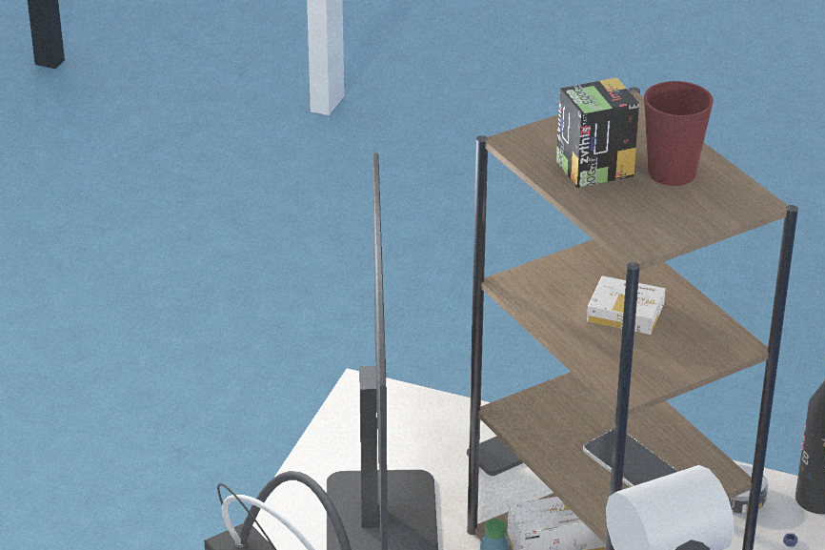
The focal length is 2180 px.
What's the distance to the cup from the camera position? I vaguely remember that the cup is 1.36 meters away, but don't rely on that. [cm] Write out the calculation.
Actual span ≈ 7.6 cm
Edges: (646, 133), (705, 133)
Span in pixels = 705 - 646 = 59 px
Depth = focal length * actual span / span in pixels = 2180 * 7.6 / 59 = 280.8 cm
